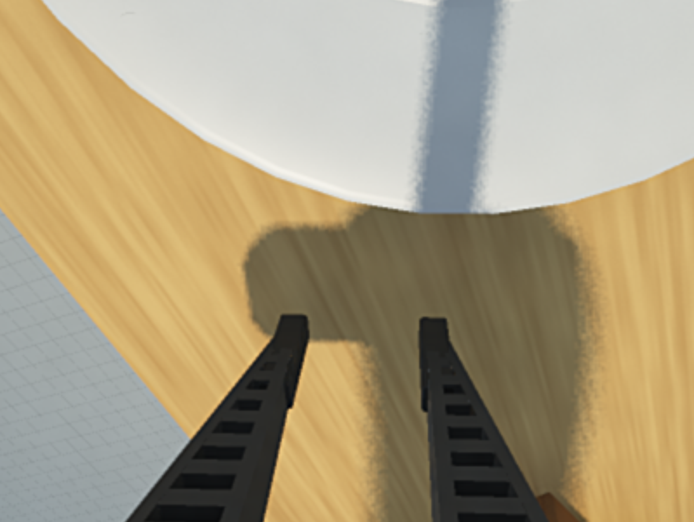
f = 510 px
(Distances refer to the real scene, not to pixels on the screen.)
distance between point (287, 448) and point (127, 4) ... 0.172 m
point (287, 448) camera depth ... 0.218 m
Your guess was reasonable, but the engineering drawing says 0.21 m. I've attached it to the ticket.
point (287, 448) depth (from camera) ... 0.21 m
